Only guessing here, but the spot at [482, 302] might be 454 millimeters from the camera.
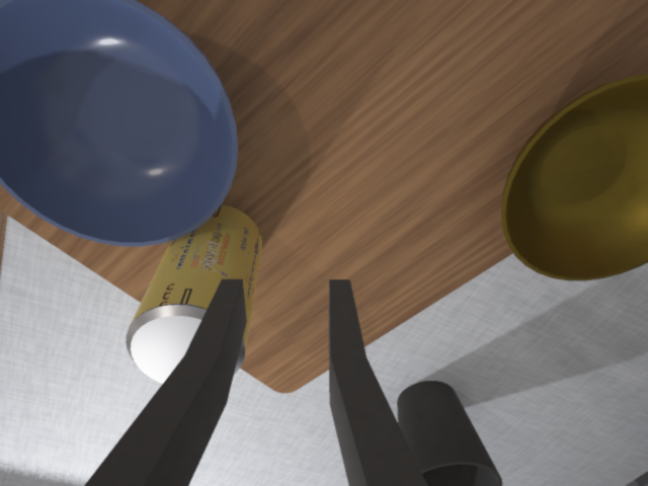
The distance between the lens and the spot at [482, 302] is 394 millimeters.
